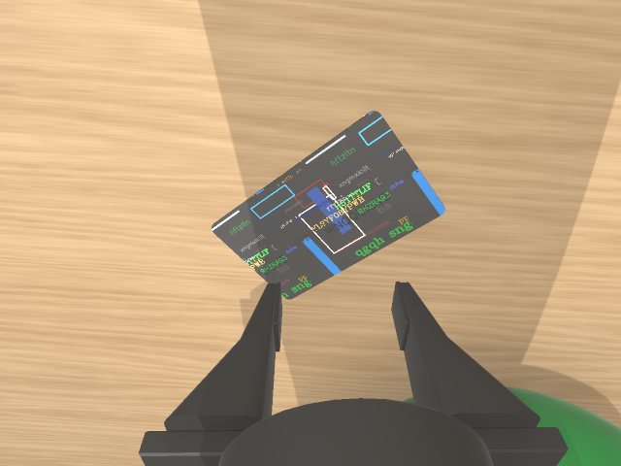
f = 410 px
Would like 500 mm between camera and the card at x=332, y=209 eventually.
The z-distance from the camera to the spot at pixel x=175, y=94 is 147 mm.
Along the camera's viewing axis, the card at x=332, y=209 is 171 mm out.
